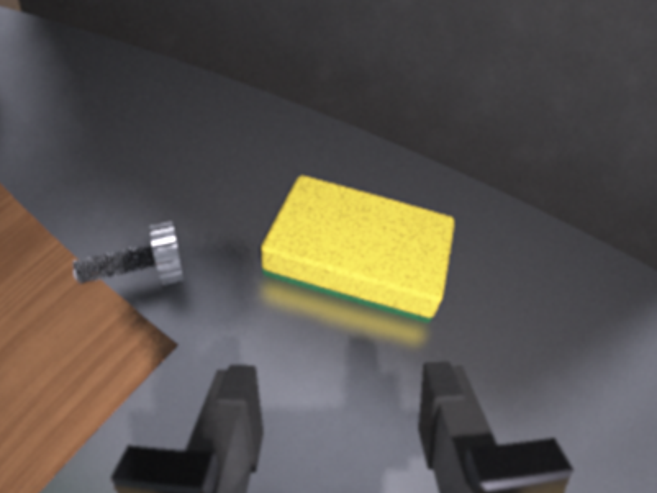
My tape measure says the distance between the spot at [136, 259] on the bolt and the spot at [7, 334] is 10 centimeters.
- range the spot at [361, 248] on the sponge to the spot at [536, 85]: 22.8 centimeters
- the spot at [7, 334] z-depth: 24.6 centimeters
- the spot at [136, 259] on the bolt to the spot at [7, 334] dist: 10 centimeters
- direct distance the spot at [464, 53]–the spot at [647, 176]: 20.1 centimeters
